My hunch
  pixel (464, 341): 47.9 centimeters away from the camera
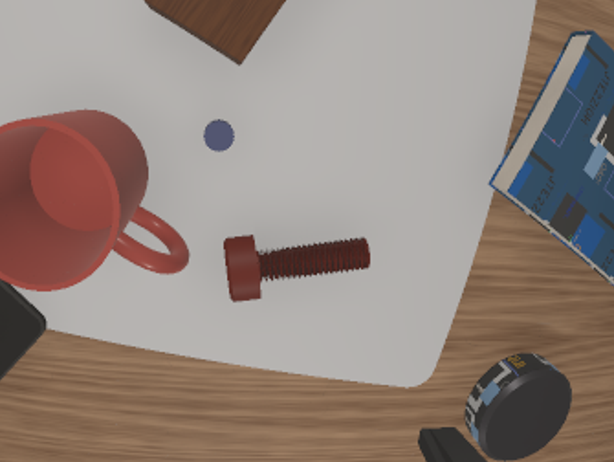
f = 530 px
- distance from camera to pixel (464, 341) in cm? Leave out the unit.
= 37
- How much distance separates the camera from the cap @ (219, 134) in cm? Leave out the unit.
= 28.2
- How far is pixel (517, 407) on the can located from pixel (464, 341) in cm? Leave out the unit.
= 6.5
